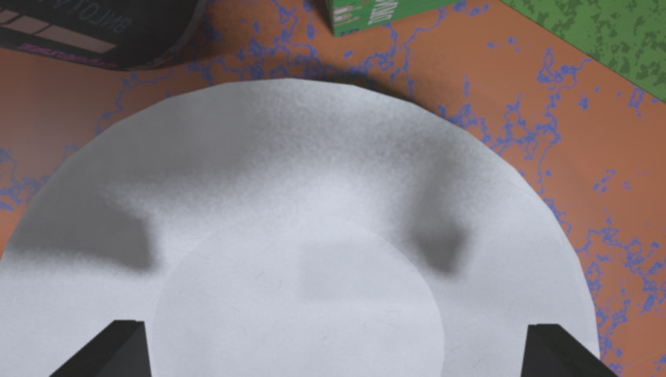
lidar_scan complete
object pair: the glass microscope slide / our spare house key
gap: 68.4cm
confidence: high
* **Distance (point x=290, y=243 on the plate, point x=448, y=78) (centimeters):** 7.2
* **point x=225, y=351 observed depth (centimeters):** 12.5
